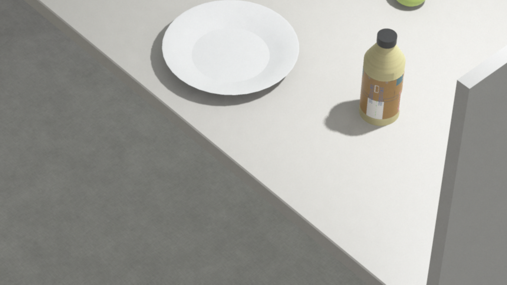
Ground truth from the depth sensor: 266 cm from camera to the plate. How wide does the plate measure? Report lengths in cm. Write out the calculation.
Depth = 266.0 cm (given)
Opposite edges: (162, 47), (298, 47)
Size in pixels = 298 - 162 = 136 px
Focal length ≈ 1690 px
True size = depth * size in pixels / focal length = 266.0 * 136 / 1690 = 21.4 cm
